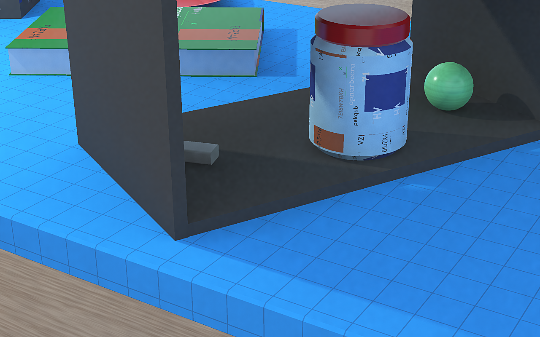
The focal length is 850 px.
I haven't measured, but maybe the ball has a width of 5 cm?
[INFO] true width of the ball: 4 cm
